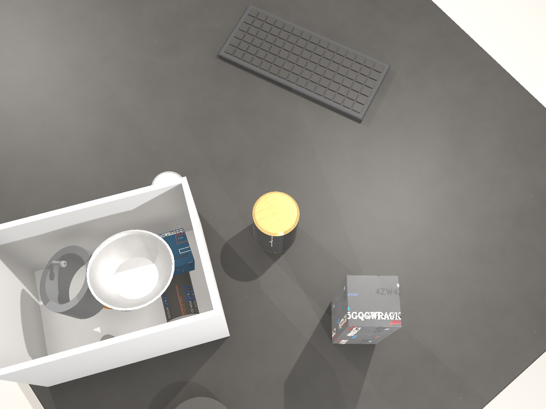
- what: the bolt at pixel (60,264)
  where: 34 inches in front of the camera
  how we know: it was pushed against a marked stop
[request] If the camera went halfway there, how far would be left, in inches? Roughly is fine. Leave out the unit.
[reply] 17
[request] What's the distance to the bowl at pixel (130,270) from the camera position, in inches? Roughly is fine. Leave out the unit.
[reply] 34
